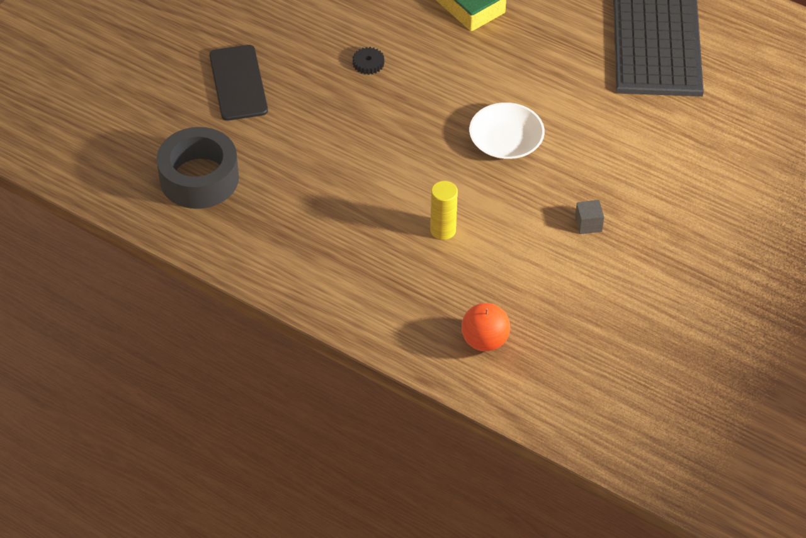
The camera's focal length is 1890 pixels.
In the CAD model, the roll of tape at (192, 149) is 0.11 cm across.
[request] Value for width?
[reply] That 0.11 cm doesn't fit this picture. I'd estimate 0.11 m.
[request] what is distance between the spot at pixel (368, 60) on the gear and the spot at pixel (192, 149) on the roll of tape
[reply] 0.32 m
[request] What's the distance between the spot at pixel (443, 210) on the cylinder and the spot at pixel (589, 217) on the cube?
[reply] 0.21 m
